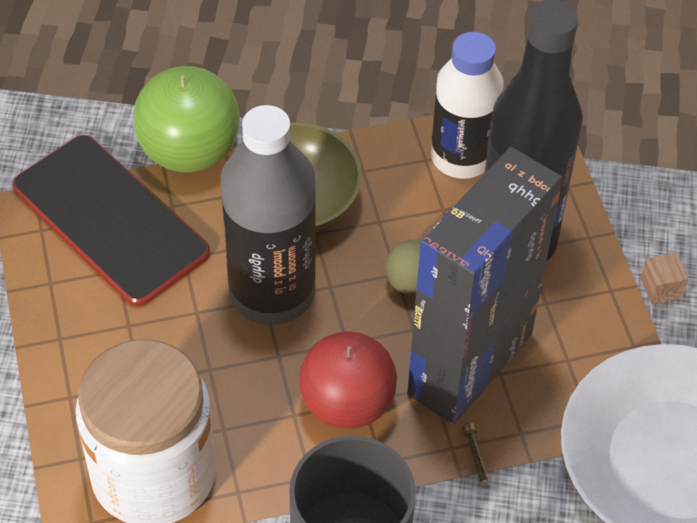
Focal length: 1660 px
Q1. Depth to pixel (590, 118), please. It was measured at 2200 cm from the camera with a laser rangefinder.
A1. It looks closer to 2189 millimeters, so I'd double-check that 2200 cm.

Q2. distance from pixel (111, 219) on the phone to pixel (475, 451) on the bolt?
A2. Approximately 322 millimeters.

